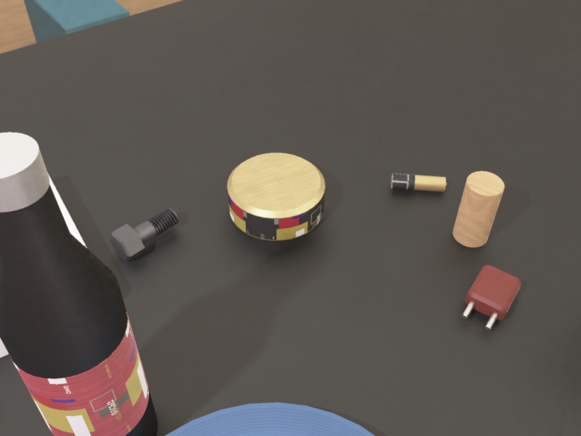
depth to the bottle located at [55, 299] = 29 centimetres
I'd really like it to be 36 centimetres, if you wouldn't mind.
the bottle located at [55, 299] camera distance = 29 centimetres
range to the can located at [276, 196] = 53 centimetres
